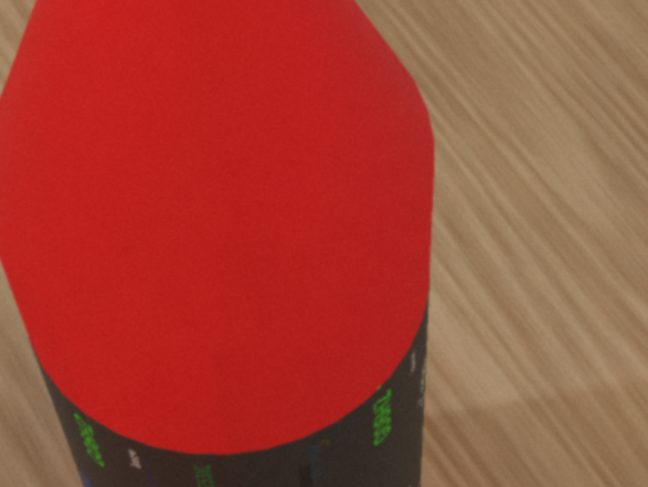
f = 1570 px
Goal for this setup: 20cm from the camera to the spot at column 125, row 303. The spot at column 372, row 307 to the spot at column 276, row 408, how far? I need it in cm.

Somewhere around 2.5cm.

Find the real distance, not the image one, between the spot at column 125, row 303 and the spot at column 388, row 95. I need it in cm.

About 5.2cm, straight-line.

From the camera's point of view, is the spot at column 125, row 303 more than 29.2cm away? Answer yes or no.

no

